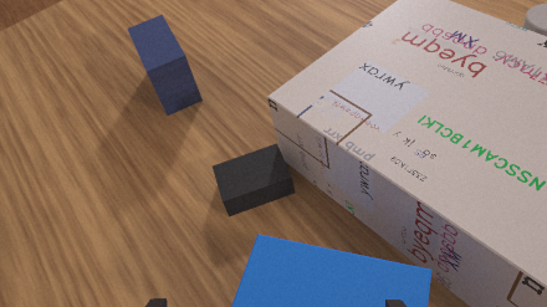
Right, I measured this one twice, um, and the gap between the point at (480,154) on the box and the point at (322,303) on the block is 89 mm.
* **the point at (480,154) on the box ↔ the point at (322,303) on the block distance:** 89 mm
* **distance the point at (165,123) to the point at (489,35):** 197 mm
